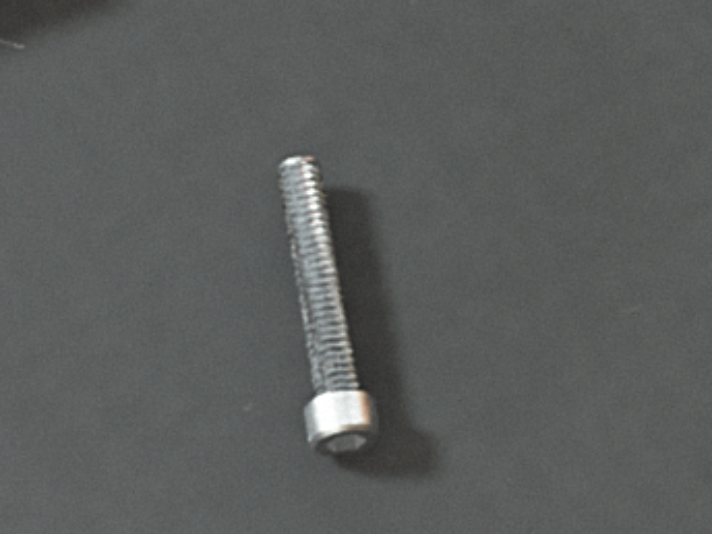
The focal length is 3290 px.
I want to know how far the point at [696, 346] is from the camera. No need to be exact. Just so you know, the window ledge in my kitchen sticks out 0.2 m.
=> about 0.58 m
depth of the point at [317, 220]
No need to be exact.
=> about 0.58 m
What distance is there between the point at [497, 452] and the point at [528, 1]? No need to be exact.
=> about 0.09 m
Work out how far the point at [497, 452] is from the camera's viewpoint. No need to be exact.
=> about 0.57 m
